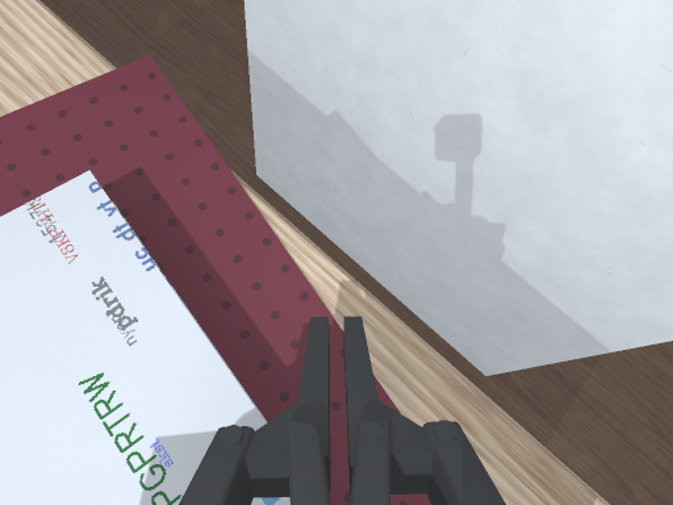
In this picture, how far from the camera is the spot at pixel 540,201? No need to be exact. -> 58 centimetres
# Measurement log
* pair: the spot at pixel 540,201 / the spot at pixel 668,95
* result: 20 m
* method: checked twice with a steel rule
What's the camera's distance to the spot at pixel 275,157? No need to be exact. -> 105 centimetres
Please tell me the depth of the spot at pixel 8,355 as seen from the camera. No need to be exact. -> 13 centimetres
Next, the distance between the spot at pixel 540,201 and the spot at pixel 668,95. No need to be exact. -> I think there's been a mix-up: it looks like 20 centimetres, not 20 m.
